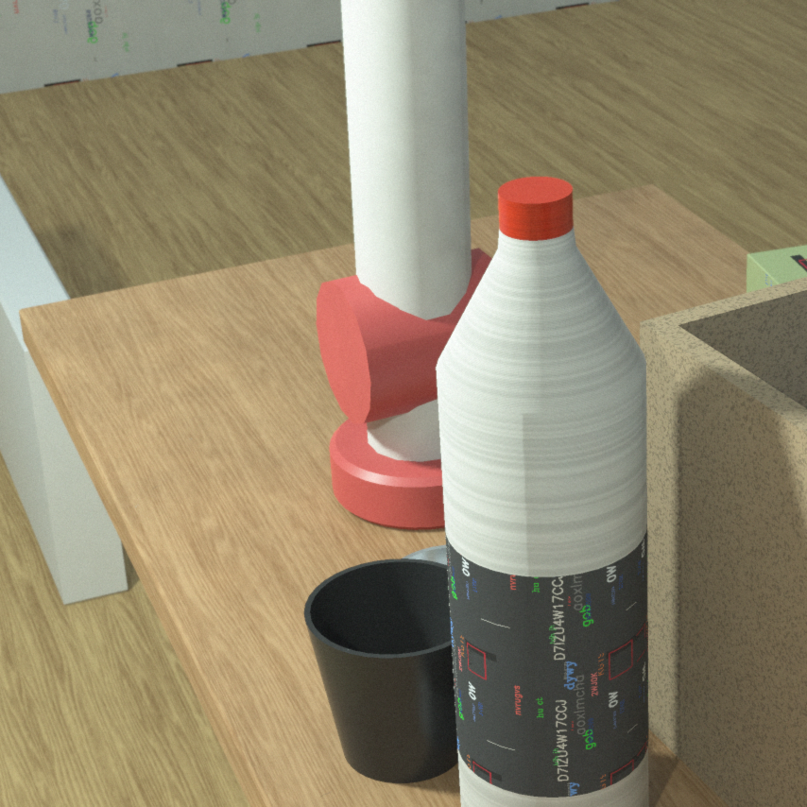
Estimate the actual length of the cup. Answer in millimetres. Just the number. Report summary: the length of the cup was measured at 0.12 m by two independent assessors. 120
